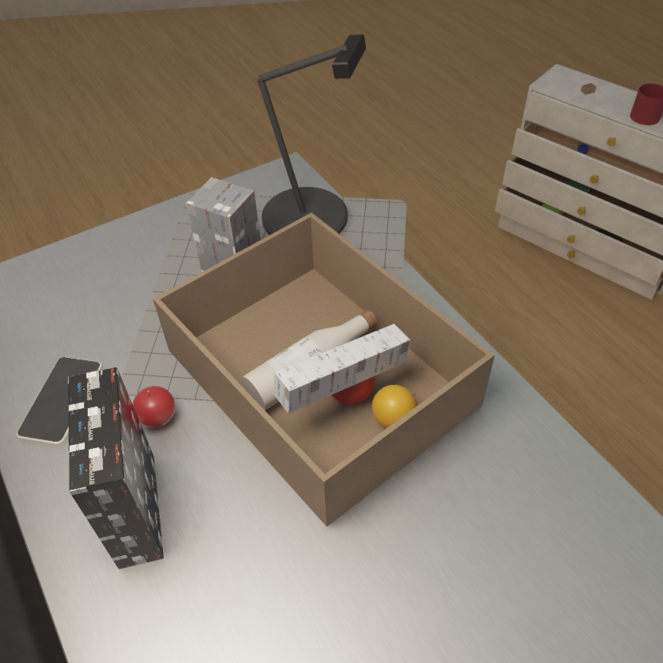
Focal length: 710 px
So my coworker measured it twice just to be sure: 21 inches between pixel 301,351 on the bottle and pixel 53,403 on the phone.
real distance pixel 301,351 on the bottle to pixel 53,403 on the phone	21 inches
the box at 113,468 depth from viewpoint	41.6 inches
